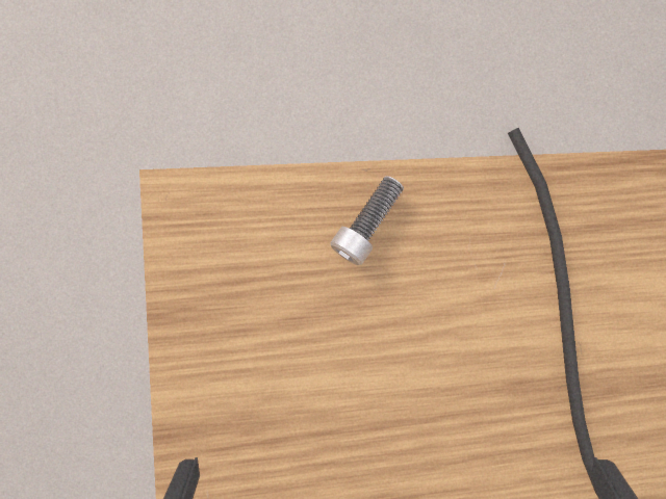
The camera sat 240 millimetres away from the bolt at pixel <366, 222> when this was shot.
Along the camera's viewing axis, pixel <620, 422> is 262 millimetres out.
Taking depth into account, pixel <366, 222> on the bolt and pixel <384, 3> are 104 millimetres apart.
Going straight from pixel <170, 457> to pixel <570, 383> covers 172 millimetres.
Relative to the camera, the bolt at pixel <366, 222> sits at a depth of 240 millimetres.
